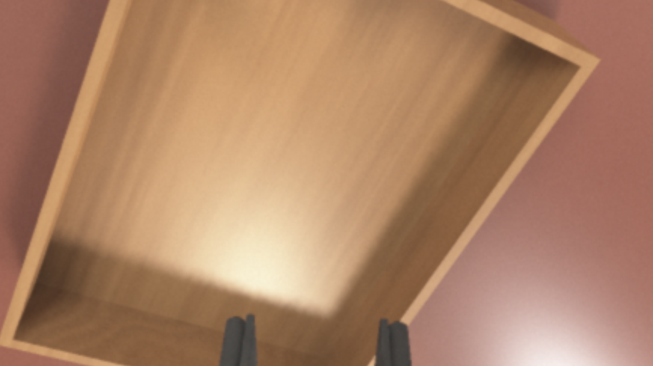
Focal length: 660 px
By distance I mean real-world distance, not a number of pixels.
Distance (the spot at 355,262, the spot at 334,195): 2.7 cm
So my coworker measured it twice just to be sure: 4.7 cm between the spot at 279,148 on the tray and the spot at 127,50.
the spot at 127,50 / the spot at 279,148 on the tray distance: 4.7 cm
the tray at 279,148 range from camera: 17.9 cm
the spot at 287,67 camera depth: 16.6 cm
